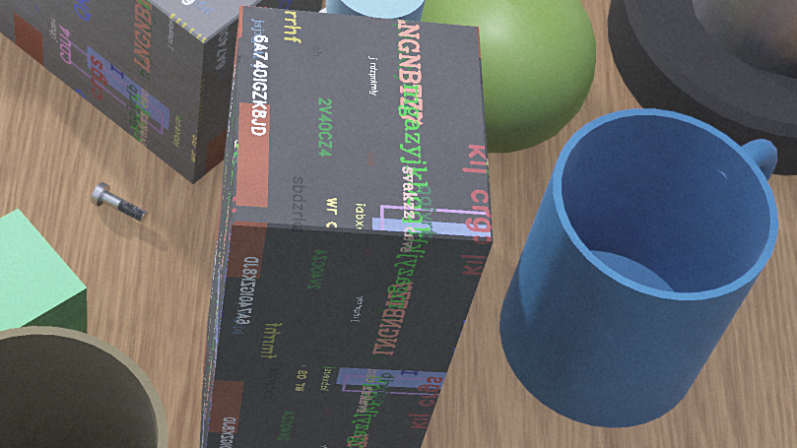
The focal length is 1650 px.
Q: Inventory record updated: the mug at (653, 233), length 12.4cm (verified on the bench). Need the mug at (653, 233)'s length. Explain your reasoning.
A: True span = 12.4 cm, as given
So the length is 12.4 cm.
